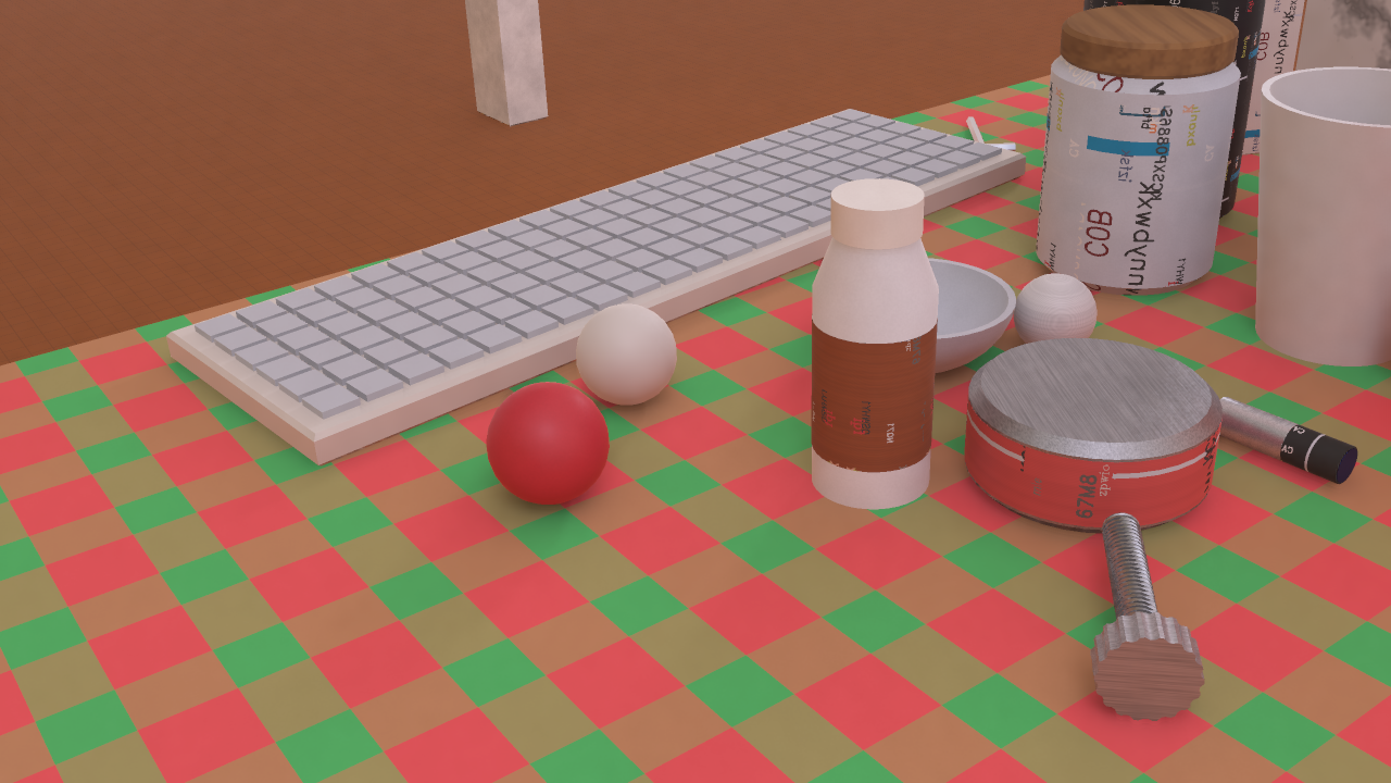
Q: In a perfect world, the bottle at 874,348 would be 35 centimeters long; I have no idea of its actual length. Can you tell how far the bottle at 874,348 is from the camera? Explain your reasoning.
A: Actual span ≈ 11.3 cm
Edge pixels: (875, 178), (875, 508)
Apparent span = 508 − 178 = 330 px
Focal length ≈ 1410 px
Depth = focal length × actual span ÷ apparent span = 1410 × 11.3 ÷ 330 = 48.3 cm
